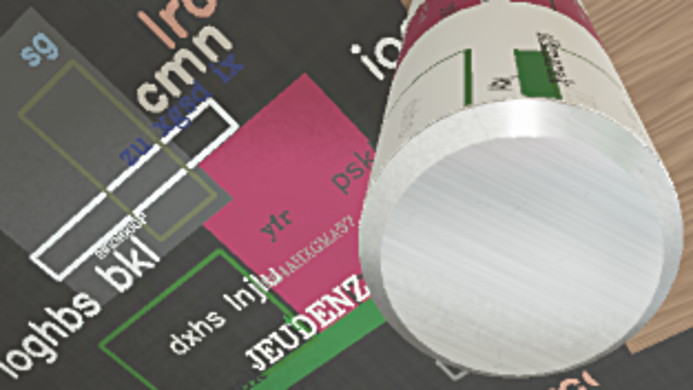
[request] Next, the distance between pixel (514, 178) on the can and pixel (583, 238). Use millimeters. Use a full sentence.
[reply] In the real scene, pixel (514, 178) on the can and pixel (583, 238) are separated by 15 millimetres, point to point.
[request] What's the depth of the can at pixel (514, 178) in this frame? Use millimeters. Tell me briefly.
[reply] The can at pixel (514, 178) sits 121 millimetres from the camera.
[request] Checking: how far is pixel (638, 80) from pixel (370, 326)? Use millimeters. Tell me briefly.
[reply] As the crow flies, pixel (638, 80) to pixel (370, 326) is 131 millimetres.
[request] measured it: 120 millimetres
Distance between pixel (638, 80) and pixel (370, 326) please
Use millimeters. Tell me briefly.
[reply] The distance from pixel (638, 80) to pixel (370, 326) is 120 millimetres.
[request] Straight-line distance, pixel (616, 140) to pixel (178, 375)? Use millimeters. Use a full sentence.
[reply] A straight line from pixel (616, 140) to pixel (178, 375) would be 225 millimetres long.
